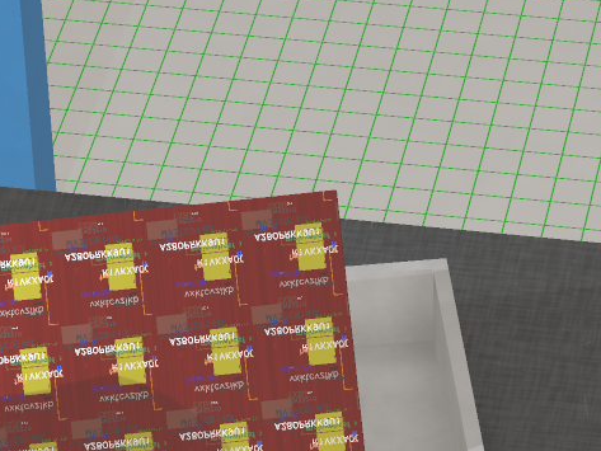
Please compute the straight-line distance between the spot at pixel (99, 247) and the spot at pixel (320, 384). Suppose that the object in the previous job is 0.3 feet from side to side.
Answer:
0.6 feet
